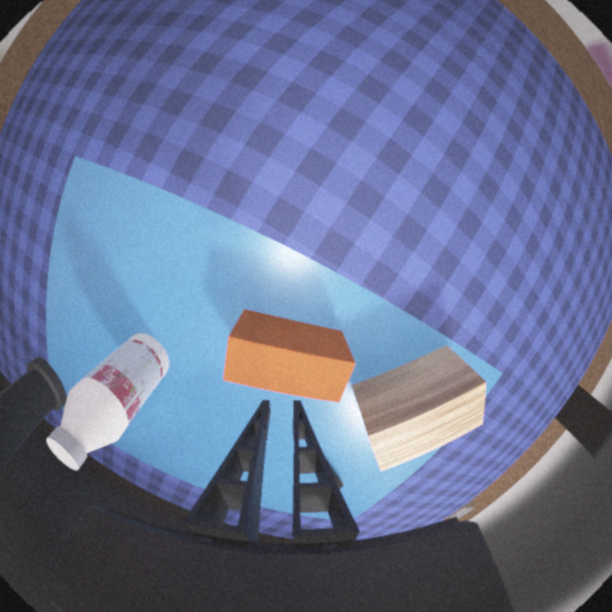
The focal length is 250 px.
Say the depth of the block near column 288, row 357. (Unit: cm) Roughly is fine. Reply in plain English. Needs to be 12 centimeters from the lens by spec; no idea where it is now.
Roughly 17 centimeters from the viewpoint.
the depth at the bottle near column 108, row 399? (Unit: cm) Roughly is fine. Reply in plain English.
Looks like 13 centimeters.
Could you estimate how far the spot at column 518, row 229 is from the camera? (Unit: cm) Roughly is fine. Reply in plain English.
Estimated at 20 centimeters.
